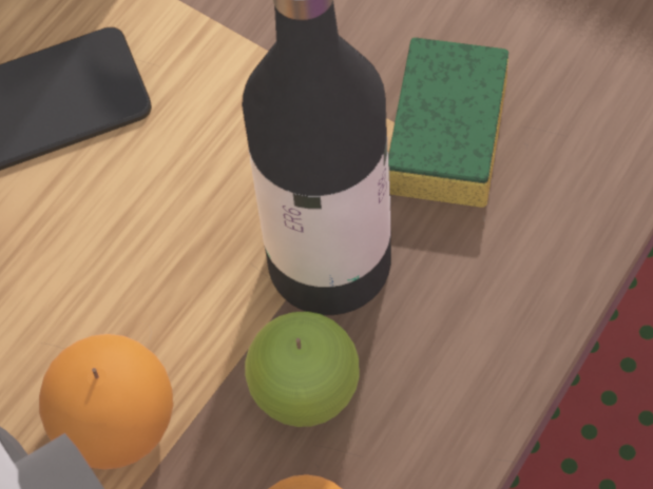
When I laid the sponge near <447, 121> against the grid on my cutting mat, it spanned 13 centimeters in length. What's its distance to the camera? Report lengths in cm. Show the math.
True size ≈ 13.0 cm (from the question)
Edge pixels: (434, 199), (459, 44)
Apparent size = √((459 - 434)² + (199 - 44)²) = 157 px
Focal length ≈ 1880 px
Depth = focal length · true size / apparent size = 1880 · 13.0 / 157 = 155.7 cm
